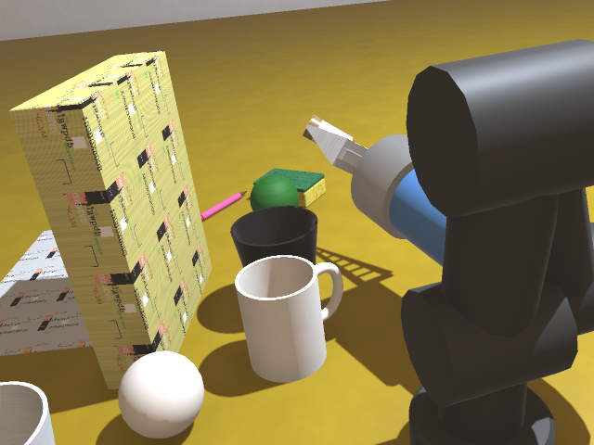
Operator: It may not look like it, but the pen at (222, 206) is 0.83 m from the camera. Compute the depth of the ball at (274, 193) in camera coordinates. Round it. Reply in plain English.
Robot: Depth: 0.73 m.
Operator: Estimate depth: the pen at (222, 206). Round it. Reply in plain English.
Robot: The depth is 0.83 m.
